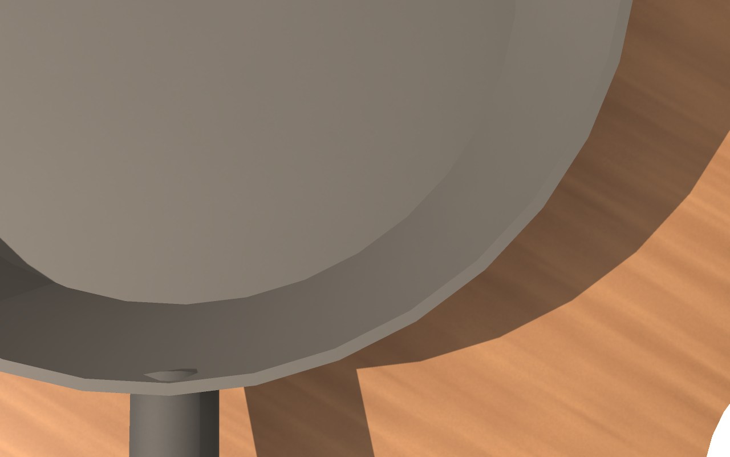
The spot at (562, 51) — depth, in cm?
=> 42.9 centimetres
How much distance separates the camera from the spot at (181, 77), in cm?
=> 45.2 centimetres
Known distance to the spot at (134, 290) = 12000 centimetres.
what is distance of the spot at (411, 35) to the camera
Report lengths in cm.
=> 45.3 centimetres
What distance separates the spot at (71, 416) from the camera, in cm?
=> 44 centimetres
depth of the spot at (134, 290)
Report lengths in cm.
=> It looks closer to 44.2 centimetres, so I'd double-check that 12000 centimetres.
